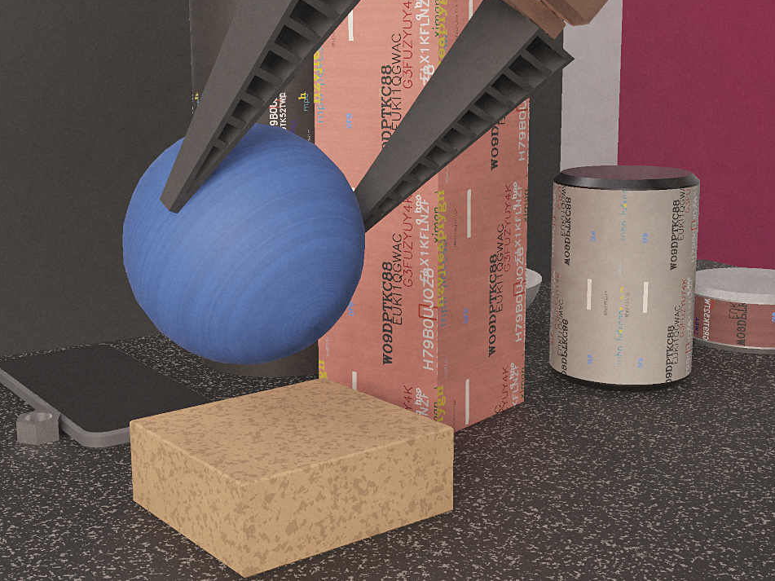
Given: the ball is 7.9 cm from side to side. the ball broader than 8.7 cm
no
